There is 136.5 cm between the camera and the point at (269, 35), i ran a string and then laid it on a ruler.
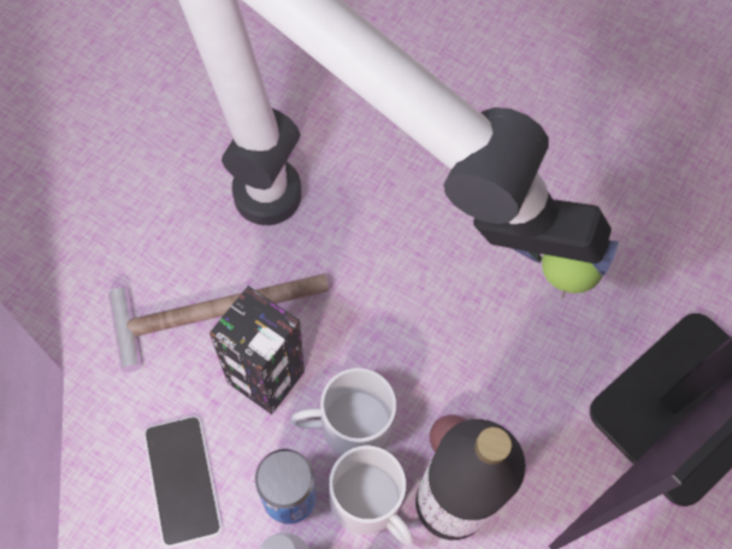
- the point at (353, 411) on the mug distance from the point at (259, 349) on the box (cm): 21.5
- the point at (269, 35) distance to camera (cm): 136.5
